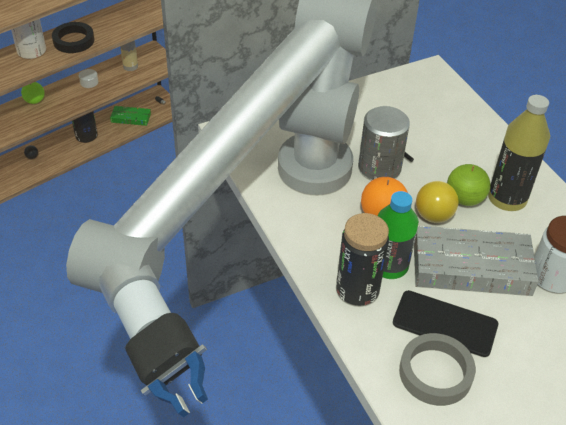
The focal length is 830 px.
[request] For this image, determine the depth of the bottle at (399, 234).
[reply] About 118.3 centimeters
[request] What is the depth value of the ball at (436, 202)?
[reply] About 129.1 centimeters
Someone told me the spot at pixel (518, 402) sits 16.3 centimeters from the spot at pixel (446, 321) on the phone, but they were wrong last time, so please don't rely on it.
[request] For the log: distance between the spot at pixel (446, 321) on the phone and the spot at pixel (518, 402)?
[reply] About 14.9 centimeters
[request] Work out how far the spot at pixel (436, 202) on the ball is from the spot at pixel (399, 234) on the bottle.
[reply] About 13.8 centimeters
